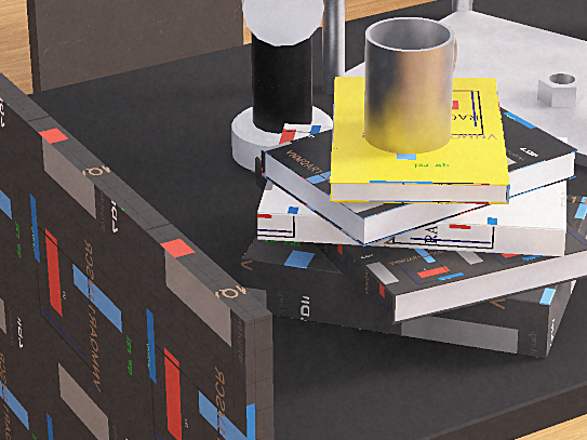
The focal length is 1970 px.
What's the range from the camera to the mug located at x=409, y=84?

The mug located at x=409, y=84 sits about 1.45 meters away.

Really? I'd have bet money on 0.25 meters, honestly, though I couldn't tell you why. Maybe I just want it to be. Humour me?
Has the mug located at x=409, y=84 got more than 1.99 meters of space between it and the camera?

No.

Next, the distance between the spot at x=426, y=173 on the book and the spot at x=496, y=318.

My estimate is 0.12 meters.

